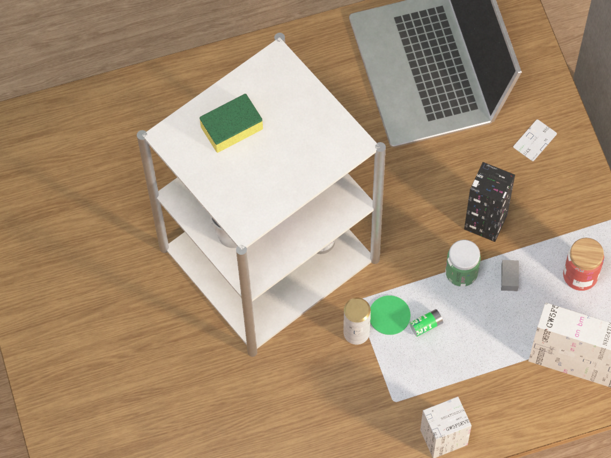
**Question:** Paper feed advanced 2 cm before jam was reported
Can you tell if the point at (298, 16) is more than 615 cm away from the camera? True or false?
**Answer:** False.

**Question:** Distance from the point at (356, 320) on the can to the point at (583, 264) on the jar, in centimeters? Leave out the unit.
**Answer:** 47

